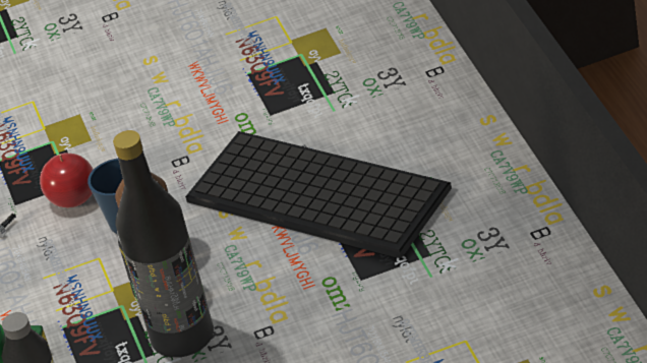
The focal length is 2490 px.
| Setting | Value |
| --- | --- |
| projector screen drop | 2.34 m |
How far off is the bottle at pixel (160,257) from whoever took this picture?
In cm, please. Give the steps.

True span ≈ 7.4 cm
Opposite edges: (124, 252), (188, 233)
Apparent span = √((188 - 124)² + (252 - 233)²) = 67 px
Depth = focal length × true span / apparent span = 2490 × 7.4 / 67 = 275.0 cm
